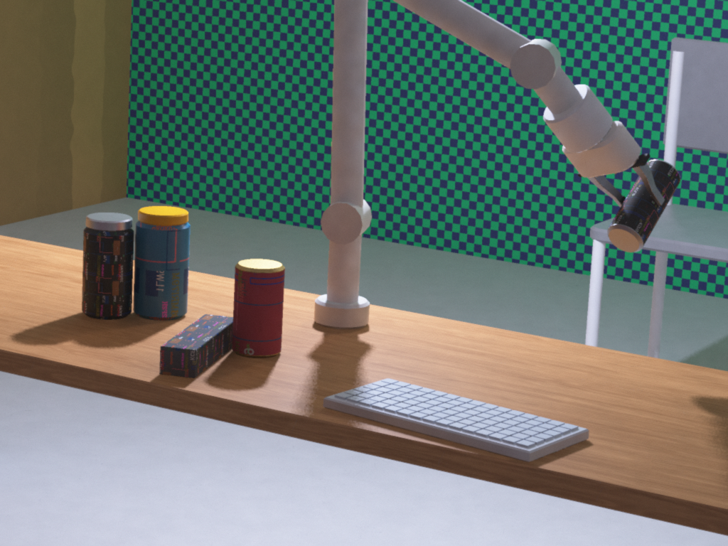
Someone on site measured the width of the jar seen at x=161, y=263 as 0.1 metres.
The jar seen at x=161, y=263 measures 0.1 metres across.
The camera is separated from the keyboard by 3.36 metres.
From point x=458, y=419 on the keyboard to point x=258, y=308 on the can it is 0.52 metres.
